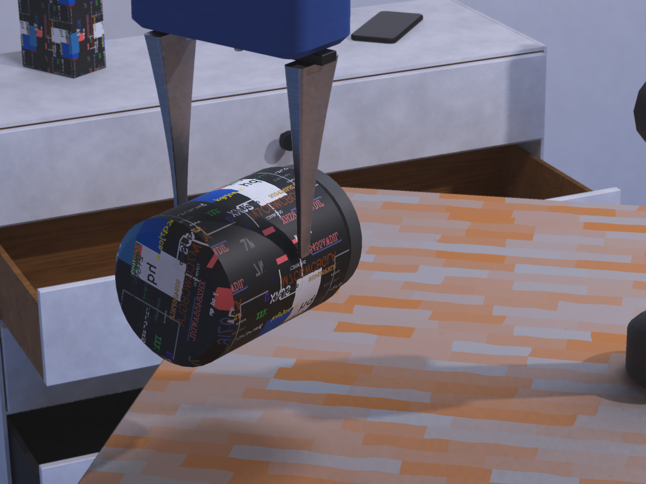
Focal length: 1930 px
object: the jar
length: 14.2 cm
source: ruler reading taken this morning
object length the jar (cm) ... 14.2
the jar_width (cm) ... 8
